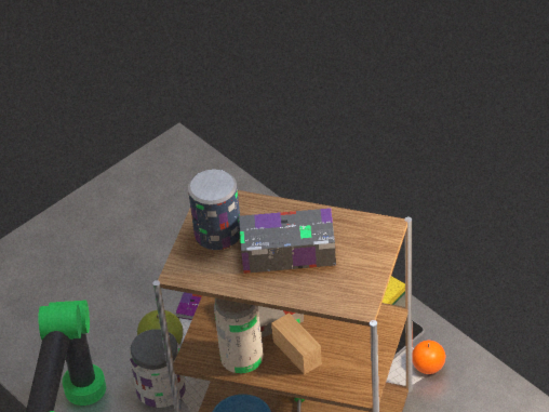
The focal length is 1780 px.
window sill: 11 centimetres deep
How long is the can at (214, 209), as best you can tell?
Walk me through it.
Depth ≈ 272.8 cm
Edge pixels: (210, 169), (219, 249)
Span in the image = √((219 − 210)² + (249 − 169)²) = 81 px
Real span = depth × span in the image / focal length = 272.8 × 81 / 1780 = 12.4 cm
